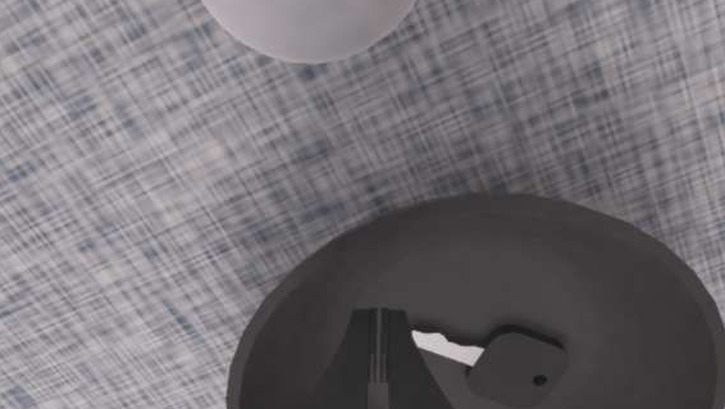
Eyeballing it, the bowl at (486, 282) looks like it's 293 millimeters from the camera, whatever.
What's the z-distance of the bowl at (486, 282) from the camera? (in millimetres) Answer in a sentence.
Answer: It's roughly 173 millimeters from the lens.
